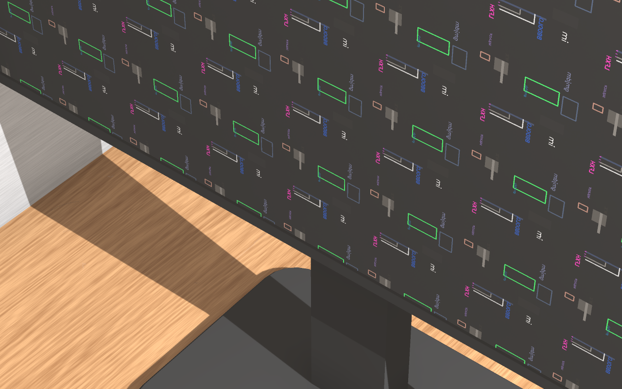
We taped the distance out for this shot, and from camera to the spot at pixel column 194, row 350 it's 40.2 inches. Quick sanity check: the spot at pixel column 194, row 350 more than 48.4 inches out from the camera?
No.

